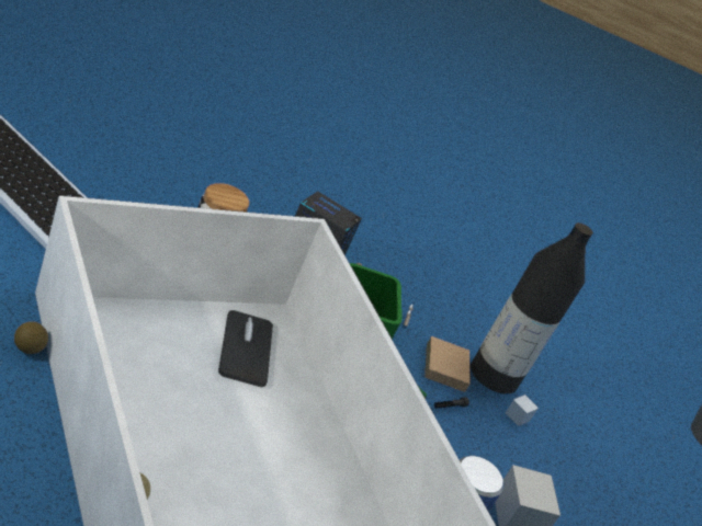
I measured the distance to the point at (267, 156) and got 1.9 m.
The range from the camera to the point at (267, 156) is 1.9 m.
